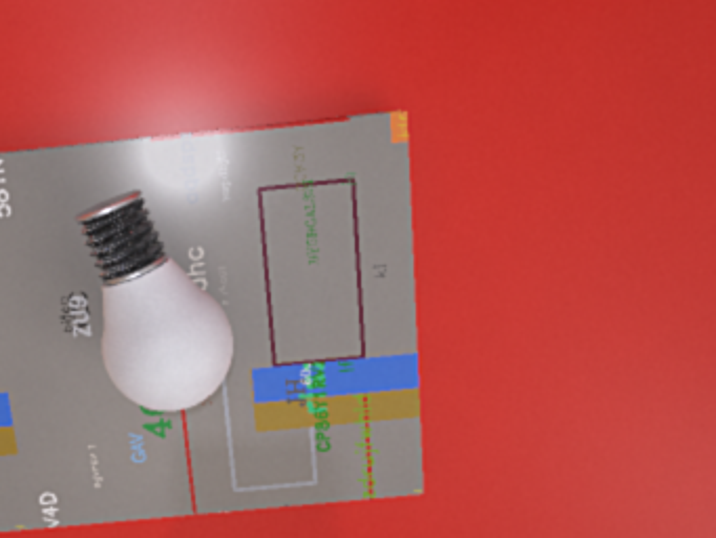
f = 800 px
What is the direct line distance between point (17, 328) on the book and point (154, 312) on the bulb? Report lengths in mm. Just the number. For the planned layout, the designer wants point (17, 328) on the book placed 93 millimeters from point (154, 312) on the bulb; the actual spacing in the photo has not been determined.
72
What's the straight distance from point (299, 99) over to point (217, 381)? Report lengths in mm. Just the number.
110
